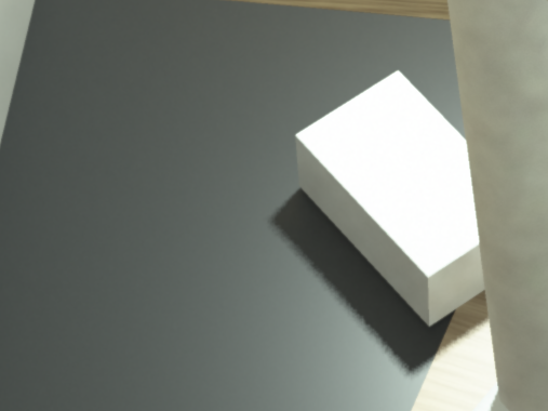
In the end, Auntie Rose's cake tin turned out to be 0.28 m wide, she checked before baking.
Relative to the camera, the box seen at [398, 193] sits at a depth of 2.2 m.
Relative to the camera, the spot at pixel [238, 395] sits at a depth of 2.2 m.
